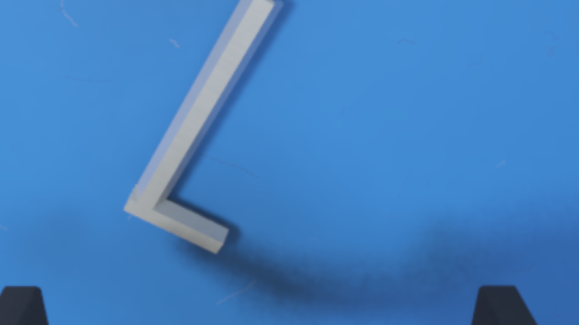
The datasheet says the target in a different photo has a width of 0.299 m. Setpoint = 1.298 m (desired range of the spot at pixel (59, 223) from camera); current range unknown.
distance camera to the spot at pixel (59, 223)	0.183 m.
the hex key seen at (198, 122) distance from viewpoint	0.152 m.
